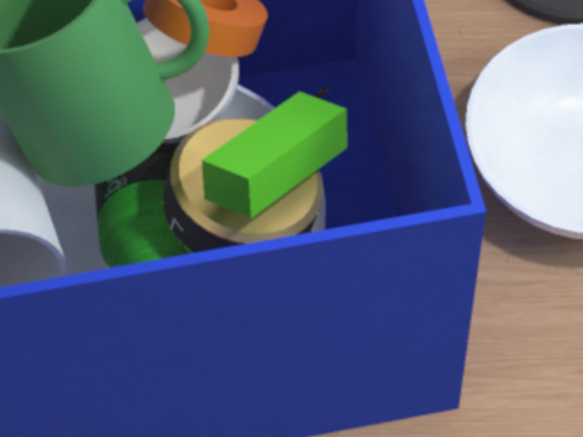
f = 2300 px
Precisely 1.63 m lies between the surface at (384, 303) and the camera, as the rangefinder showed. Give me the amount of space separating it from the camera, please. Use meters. 1.63 m
